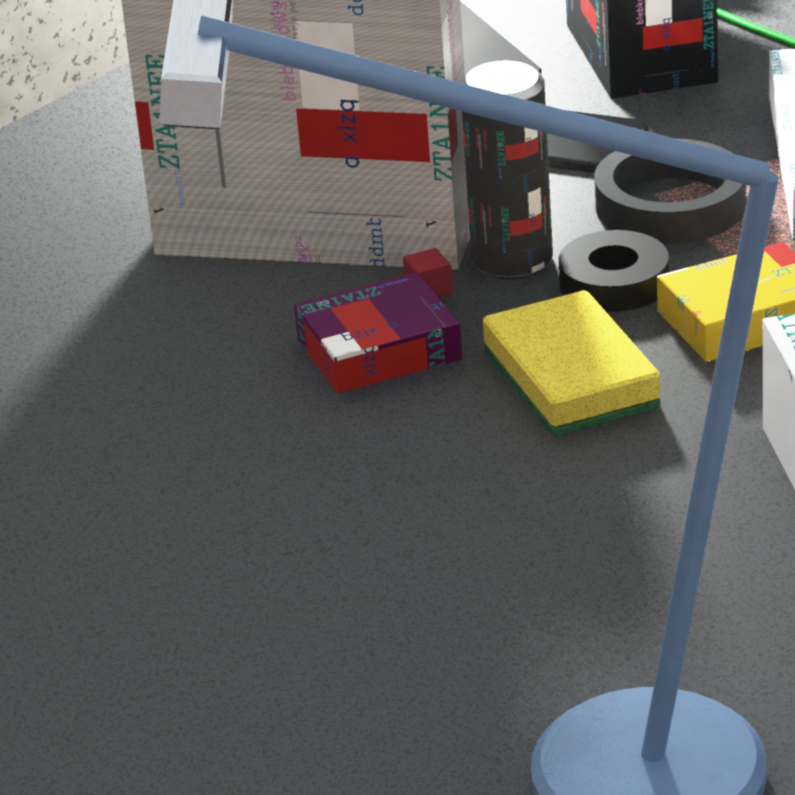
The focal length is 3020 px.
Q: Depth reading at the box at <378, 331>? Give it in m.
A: Estimated at 1.84 metres.
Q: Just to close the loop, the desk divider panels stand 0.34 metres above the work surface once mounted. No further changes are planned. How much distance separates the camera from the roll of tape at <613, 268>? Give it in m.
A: 1.95 metres or so.
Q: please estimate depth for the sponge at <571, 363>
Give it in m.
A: Depth: 1.81 metres.
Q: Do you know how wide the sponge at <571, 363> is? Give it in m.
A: Approximately 0.08 metres.
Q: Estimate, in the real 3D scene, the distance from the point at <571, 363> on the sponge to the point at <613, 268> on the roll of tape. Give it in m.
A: The distance is about 0.16 metres.
